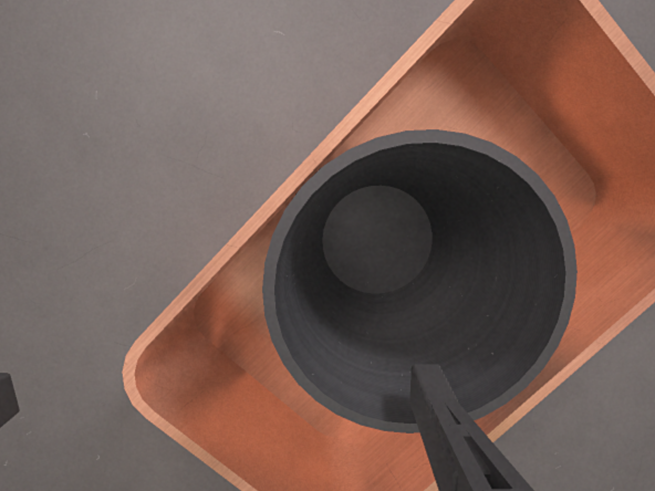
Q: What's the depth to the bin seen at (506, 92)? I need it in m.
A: The distance between the lens and the bin seen at (506, 92) is 0.152 metres.
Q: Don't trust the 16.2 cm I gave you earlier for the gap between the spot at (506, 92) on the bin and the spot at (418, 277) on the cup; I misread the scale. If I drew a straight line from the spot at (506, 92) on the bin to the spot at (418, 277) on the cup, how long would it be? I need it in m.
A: From the spot at (506, 92) on the bin to the spot at (418, 277) on the cup it is 0.091 metres.
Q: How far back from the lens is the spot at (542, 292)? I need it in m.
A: The spot at (542, 292) has a depth from the camera of 0.097 metres.
